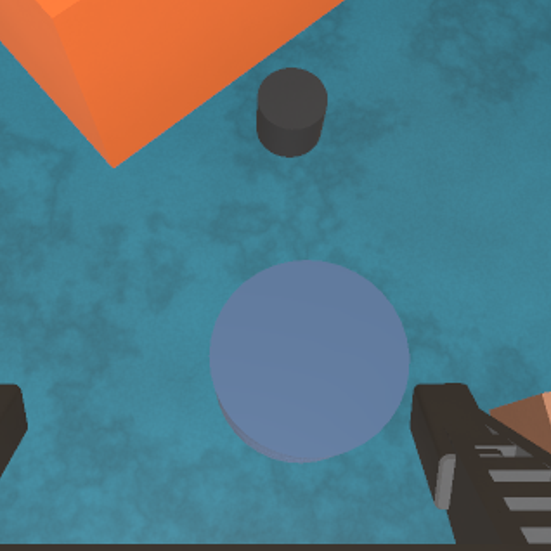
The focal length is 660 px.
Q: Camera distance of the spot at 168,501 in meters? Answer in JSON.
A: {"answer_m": 0.138}
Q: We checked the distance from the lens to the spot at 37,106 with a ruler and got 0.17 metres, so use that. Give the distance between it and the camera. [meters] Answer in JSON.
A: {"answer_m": 0.17}
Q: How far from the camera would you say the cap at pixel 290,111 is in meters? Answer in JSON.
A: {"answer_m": 0.157}
